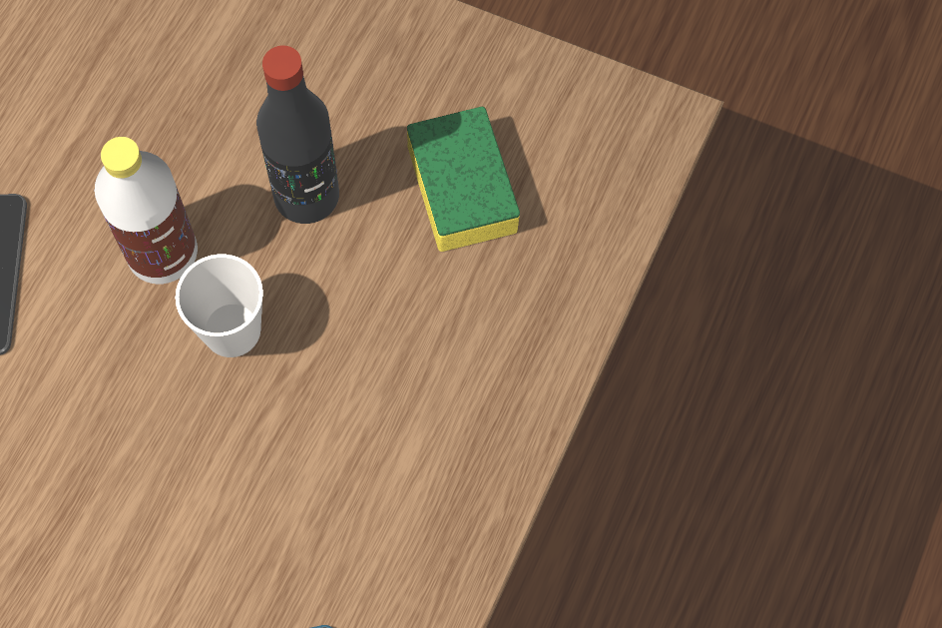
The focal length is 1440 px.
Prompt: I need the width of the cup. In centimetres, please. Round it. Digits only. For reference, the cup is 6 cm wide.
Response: 6

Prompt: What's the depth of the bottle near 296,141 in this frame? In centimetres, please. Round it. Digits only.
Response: 85

